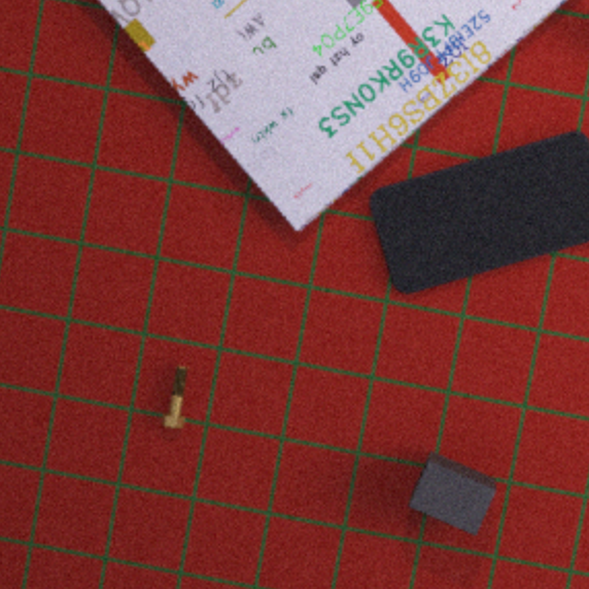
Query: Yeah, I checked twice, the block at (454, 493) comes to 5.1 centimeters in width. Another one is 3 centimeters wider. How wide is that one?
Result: 8.1 centimeters
